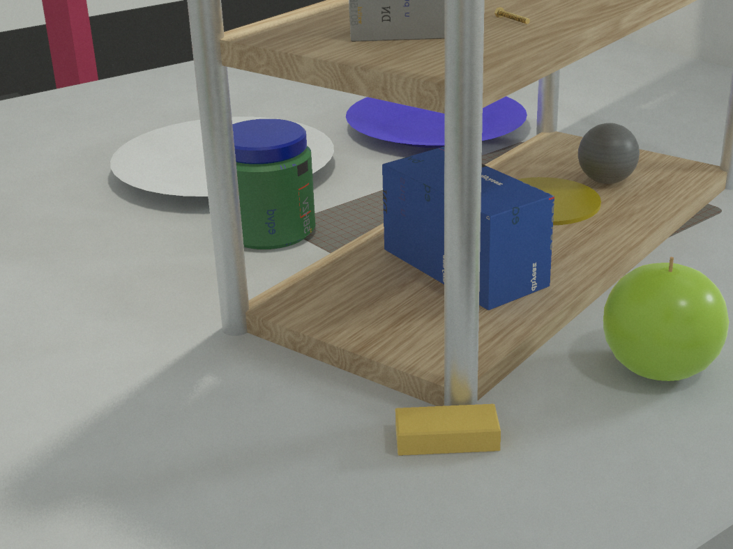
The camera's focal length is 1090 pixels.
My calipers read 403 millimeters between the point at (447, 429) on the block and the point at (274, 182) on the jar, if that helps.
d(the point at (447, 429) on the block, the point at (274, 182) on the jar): 403 millimeters
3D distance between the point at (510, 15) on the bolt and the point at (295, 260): 367 millimeters
